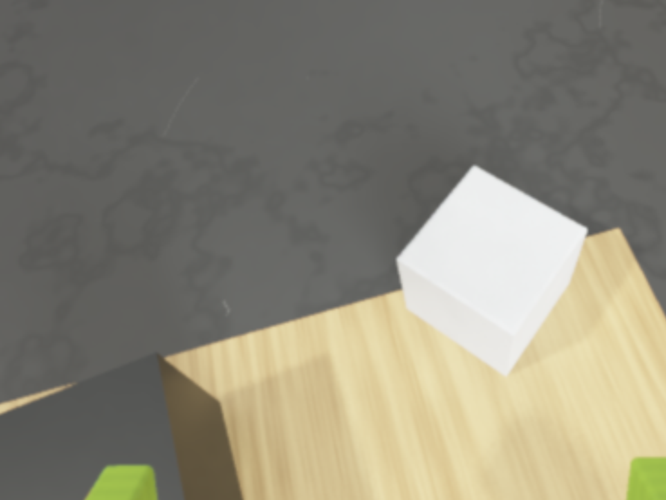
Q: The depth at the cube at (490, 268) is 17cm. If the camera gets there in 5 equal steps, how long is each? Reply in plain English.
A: It works out to 3.4cm.
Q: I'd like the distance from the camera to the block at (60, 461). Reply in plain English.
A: The camera is 15.8cm from the block at (60, 461).
